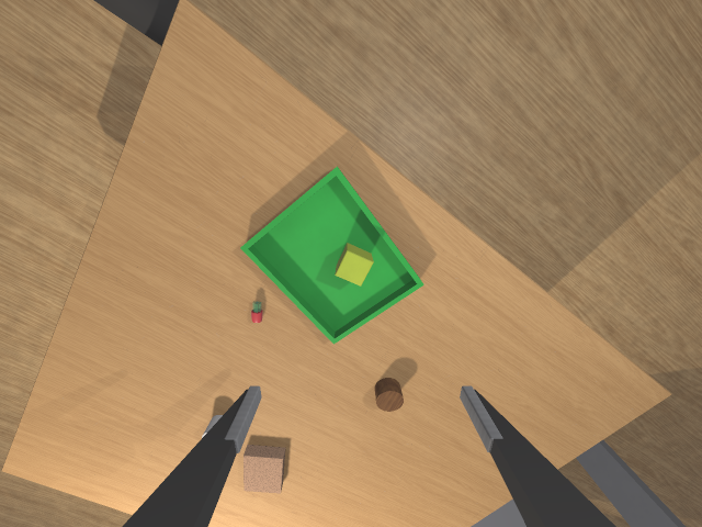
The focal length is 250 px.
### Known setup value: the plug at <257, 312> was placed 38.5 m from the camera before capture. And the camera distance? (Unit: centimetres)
That 38.5 m doesn't fit this picture. I'd estimate 38.5 cm.

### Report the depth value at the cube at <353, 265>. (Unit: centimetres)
~32.9 cm

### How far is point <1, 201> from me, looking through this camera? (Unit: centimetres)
~99.1 cm

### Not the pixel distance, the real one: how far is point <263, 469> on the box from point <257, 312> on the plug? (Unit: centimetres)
~35.8 cm

